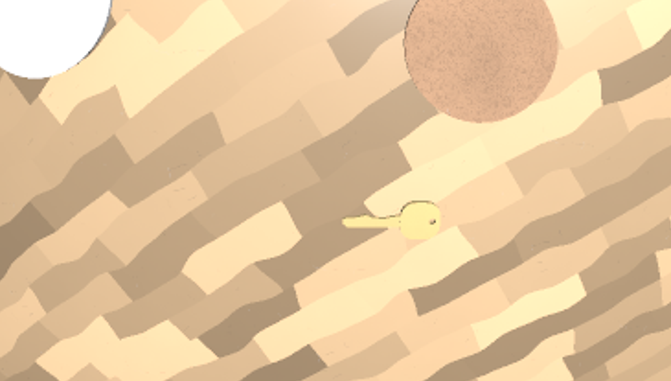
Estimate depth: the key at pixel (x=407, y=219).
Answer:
32.5 cm.
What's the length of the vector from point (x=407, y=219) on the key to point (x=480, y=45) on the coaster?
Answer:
10.9 cm.
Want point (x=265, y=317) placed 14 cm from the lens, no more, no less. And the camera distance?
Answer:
35.4 cm.
